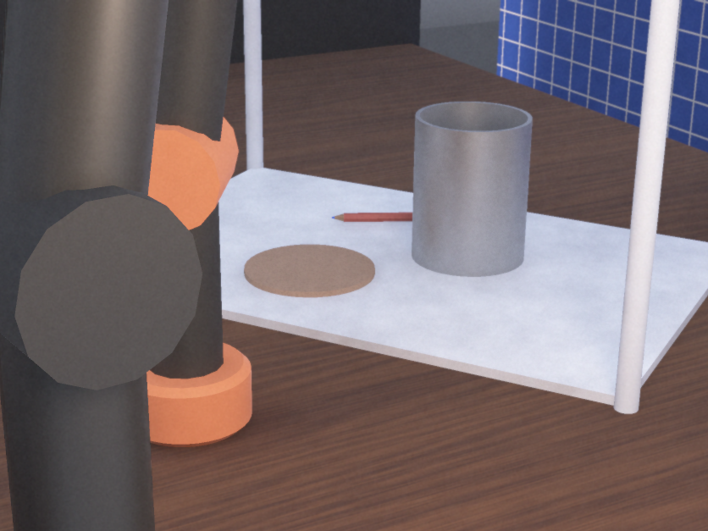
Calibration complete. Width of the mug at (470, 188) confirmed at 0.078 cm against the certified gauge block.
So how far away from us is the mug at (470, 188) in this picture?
Estimated at 0.921 m.
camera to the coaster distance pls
Its depth is about 0.942 m.
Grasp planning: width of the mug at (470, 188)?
That 0.078 cm doesn't fit this picture. I'd estimate 0.078 m.
